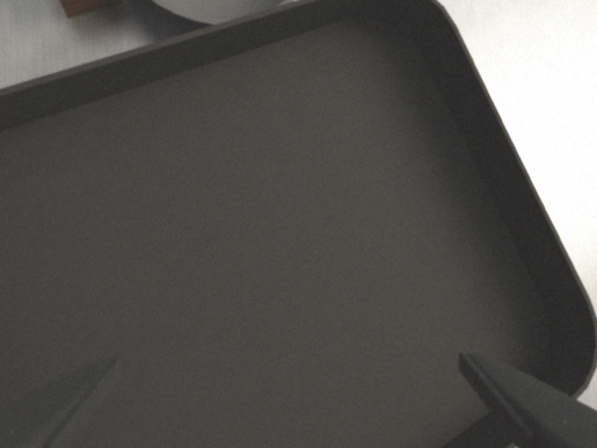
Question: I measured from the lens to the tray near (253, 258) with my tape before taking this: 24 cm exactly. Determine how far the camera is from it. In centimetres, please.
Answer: 24

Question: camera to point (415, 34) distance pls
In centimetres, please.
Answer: 28.2

